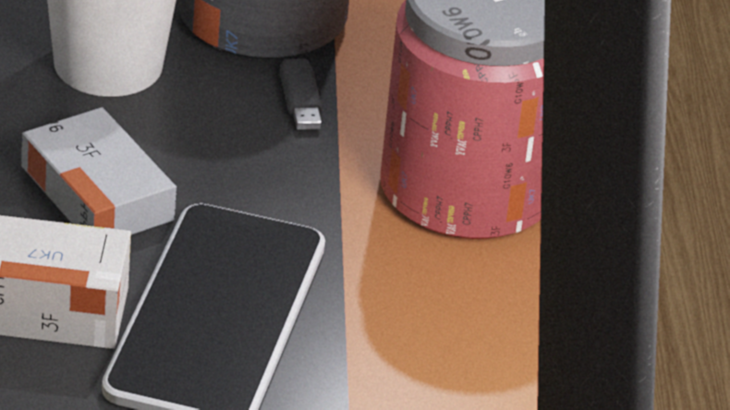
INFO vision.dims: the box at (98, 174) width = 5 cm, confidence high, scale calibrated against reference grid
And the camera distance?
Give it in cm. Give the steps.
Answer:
True size ≈ 5.0 cm (your figure)
Opposite edges: (61, 211), (134, 142)
Size in the image = √((134 - 61)² + (211 - 142)²) = 100 px
Focal length ≈ 3430 px
Depth = focal length · true size / size in the image = 3430 · 5.0 / 100 = 171.5 cm
